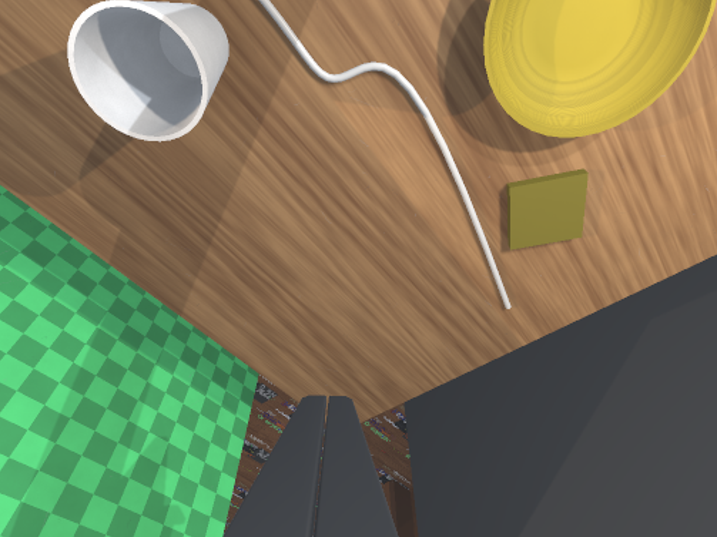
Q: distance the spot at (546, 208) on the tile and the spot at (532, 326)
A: 161mm
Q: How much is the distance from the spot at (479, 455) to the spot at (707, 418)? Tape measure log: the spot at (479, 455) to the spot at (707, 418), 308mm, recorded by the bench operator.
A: 308mm
